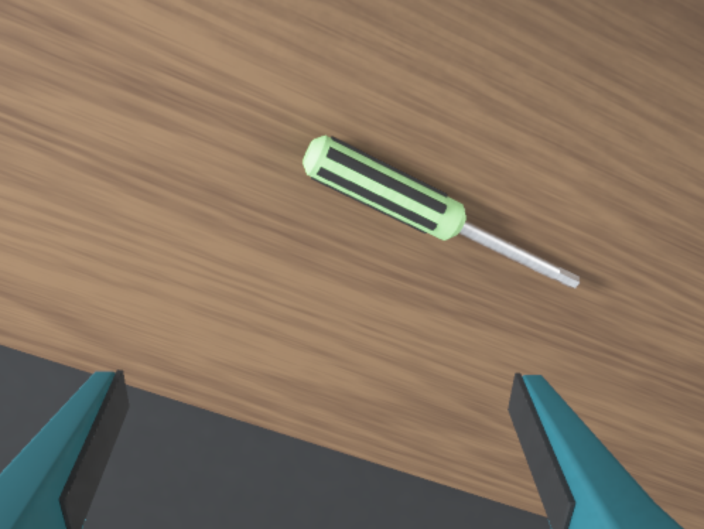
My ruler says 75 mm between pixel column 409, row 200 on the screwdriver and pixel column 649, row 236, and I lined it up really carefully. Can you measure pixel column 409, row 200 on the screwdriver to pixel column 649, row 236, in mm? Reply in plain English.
I get 75 mm.

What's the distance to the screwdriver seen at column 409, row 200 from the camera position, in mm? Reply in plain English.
Depth: 171 mm.

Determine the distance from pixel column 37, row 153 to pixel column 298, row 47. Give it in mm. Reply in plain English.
75 mm

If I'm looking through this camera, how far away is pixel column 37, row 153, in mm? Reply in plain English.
It's 171 mm away.

